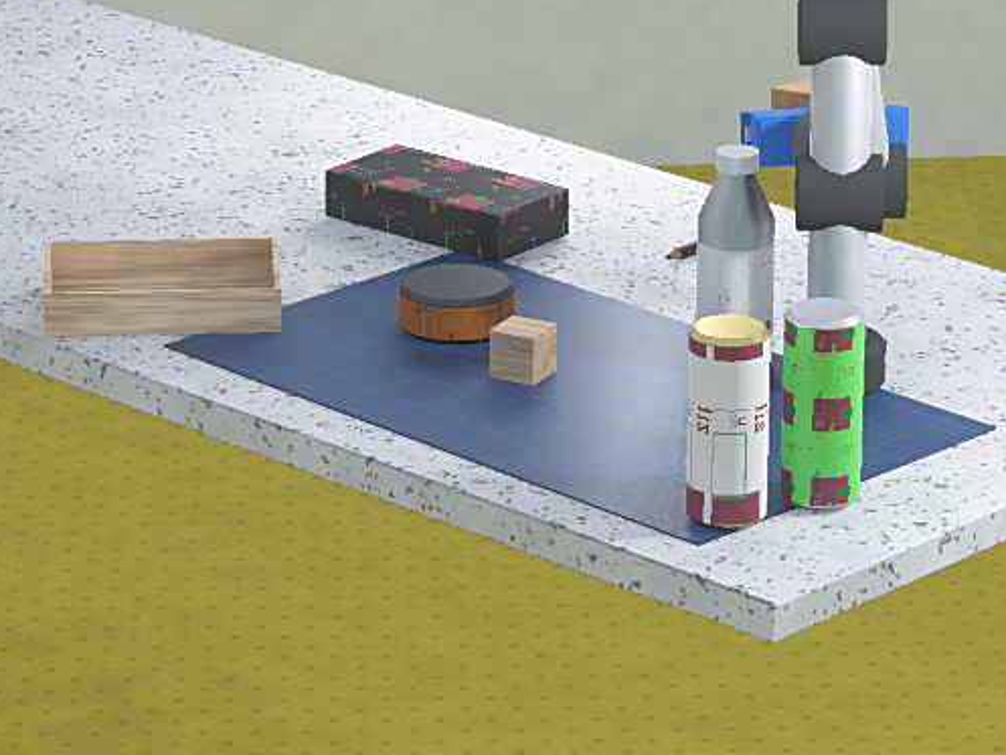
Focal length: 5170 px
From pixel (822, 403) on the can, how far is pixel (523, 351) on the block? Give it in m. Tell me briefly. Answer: I'd say 0.32 m.
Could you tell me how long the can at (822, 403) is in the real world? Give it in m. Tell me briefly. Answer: That's around 0.14 m.
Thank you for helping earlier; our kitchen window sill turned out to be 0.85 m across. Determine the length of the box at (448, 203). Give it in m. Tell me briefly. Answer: 0.2 m.
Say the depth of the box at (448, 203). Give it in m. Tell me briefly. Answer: Approximately 3.9 m.
